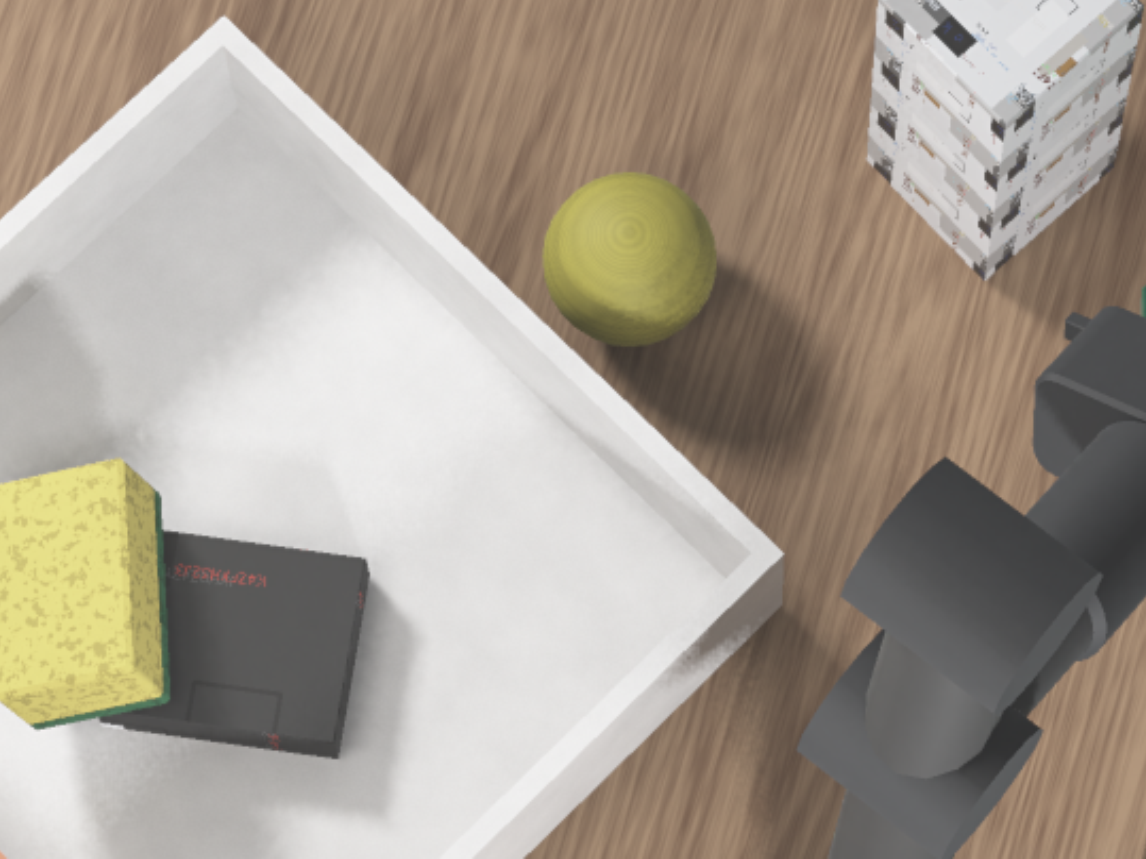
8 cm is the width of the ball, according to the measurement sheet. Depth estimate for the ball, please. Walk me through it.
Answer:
Real size: about 8.0 cm (your figure)
Opposite edges: (568, 198), (690, 320)
Apparent size = sqrt((690 - 568)^2 + (320 - 198)^2) = 173 px
Focal length: about 6030 px
Depth = focal length * real size / apparent size = 6030 * 8.0 / 173 = 278.8 cm
